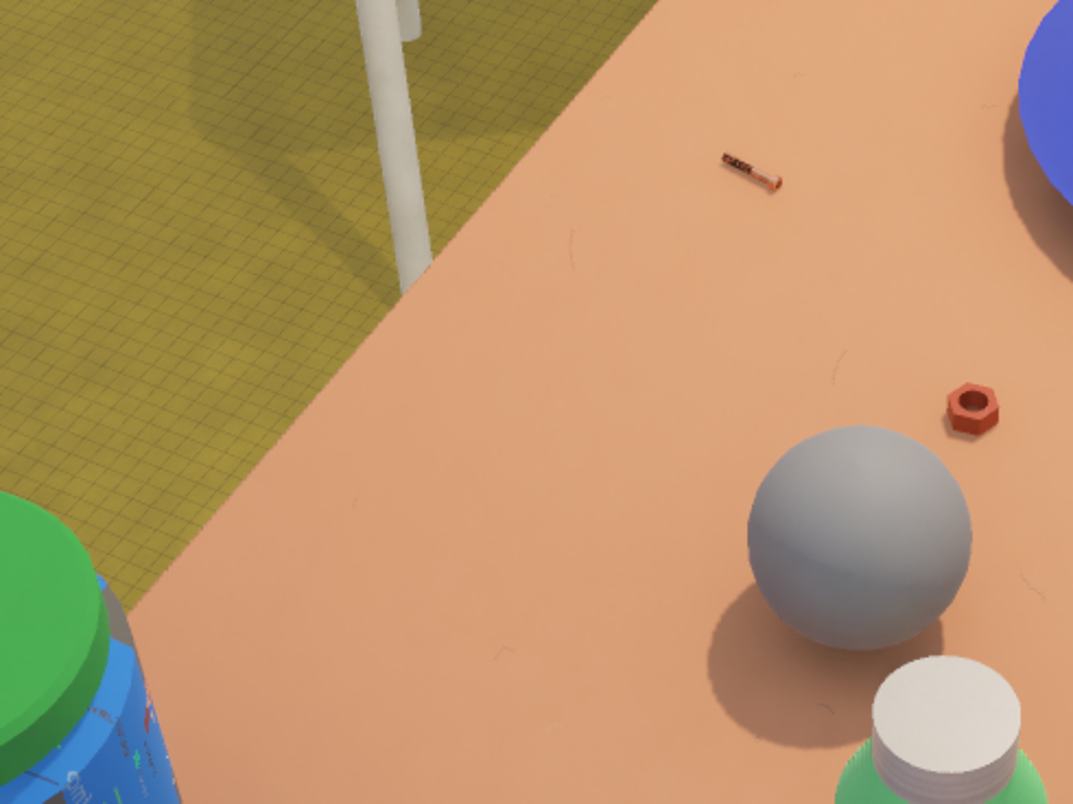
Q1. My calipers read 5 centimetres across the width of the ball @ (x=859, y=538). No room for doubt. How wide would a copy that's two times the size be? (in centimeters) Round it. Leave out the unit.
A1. 10

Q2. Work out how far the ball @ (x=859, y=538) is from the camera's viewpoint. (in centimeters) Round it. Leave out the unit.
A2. 58

